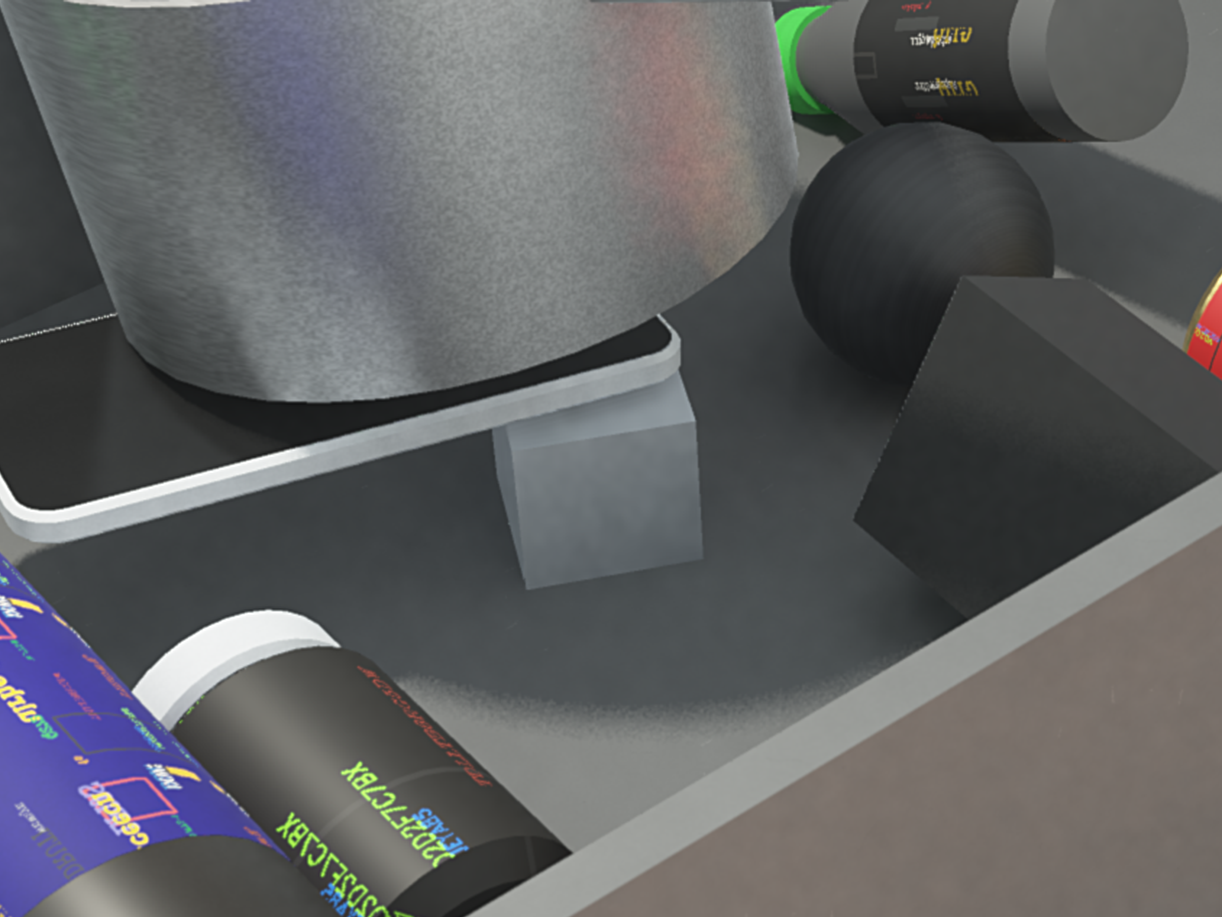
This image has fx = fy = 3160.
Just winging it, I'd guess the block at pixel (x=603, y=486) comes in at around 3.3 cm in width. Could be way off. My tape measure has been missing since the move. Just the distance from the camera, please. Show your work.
Actual size ≈ 4.6 cm
Opposite edges: (506, 510), (697, 462)
Size in pixels = √((697 − 506)² + (510 − 462)²) = 197 px
Depth = focal length × actual size ÷ size in pixels = 3160 × 4.6 ÷ 197 = 73.8 cm
